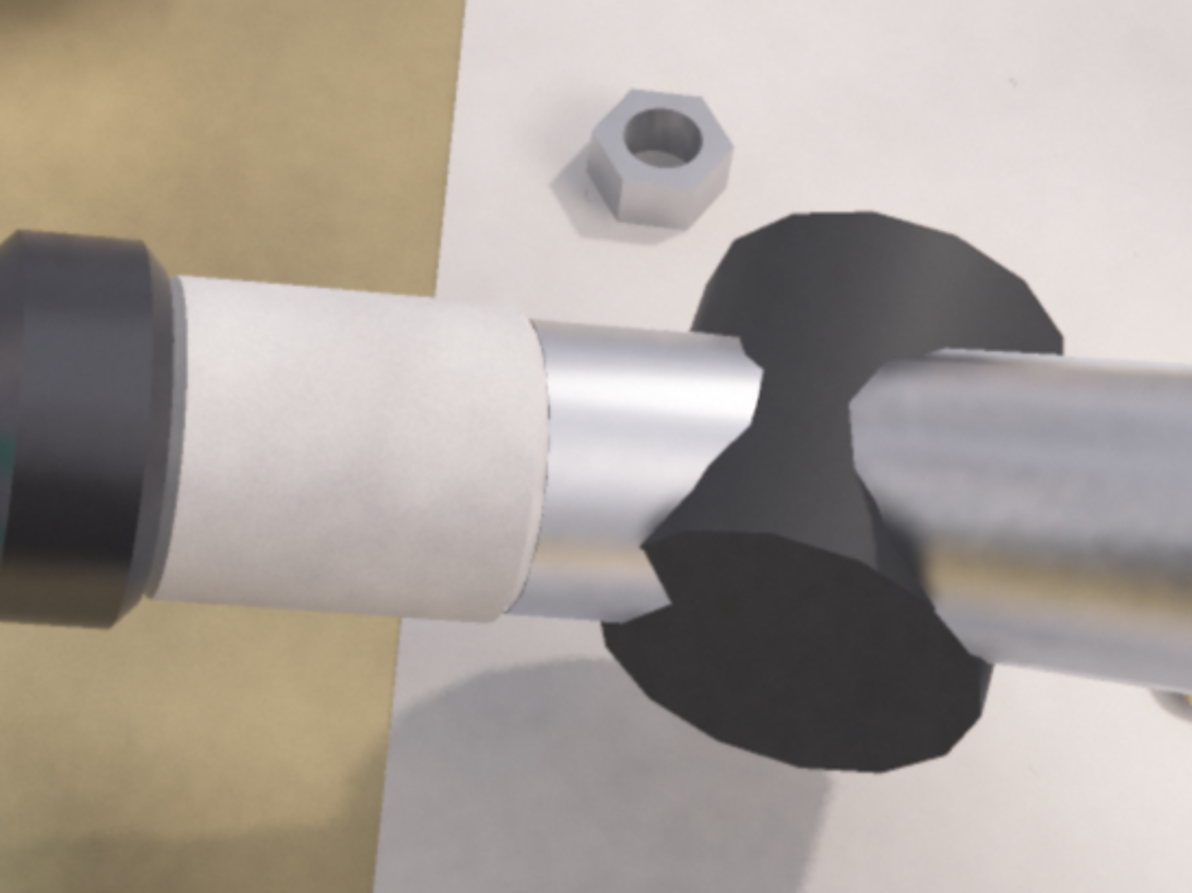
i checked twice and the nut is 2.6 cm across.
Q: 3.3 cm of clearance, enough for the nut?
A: Yes.
